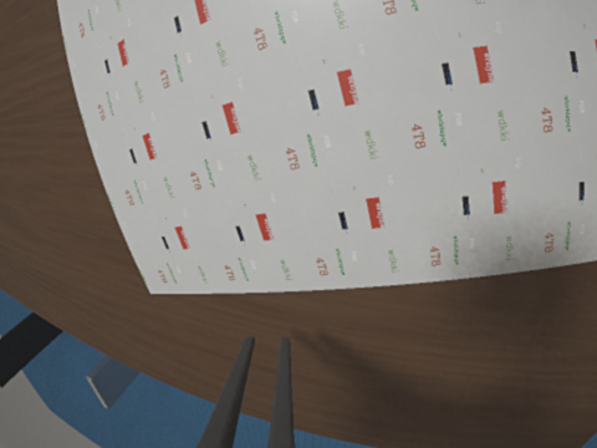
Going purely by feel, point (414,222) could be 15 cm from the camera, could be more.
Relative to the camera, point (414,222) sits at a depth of 14 cm.
